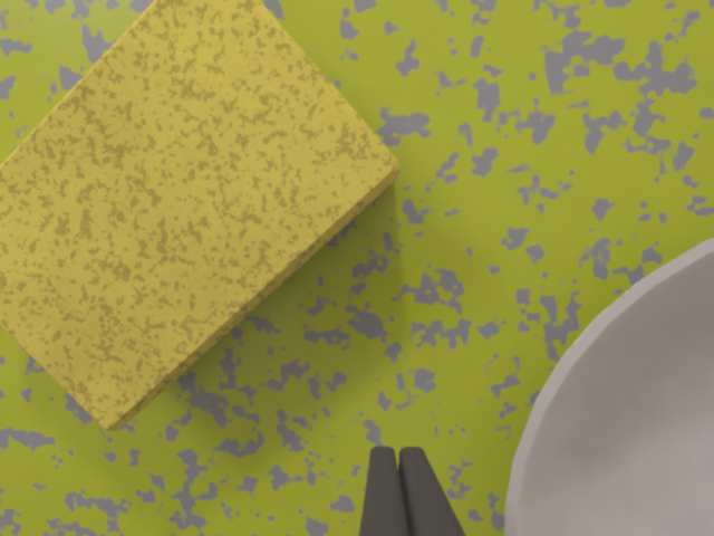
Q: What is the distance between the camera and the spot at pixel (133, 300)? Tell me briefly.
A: Close to 10.9 centimetres.
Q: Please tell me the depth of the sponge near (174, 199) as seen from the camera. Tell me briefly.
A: It's about 10.5 centimetres away.
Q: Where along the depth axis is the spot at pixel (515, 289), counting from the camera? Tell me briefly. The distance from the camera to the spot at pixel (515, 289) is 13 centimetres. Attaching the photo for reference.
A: Depth: 13 centimetres.
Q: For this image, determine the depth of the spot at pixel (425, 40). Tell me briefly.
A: That's 12.1 centimetres.
